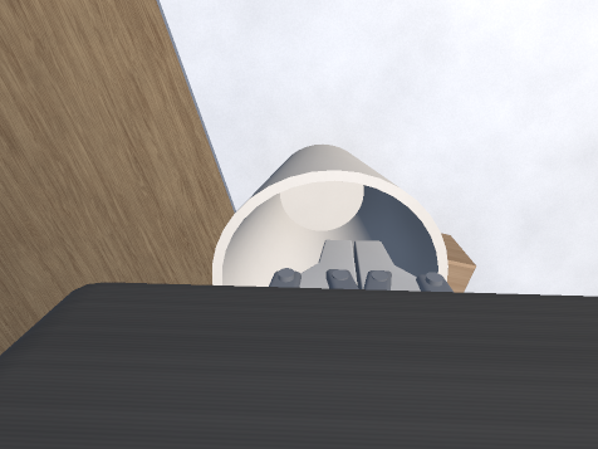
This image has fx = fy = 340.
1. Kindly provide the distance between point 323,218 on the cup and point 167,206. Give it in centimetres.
92
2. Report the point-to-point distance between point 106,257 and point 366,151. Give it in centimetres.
113
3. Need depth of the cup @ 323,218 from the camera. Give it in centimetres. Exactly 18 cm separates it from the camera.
18
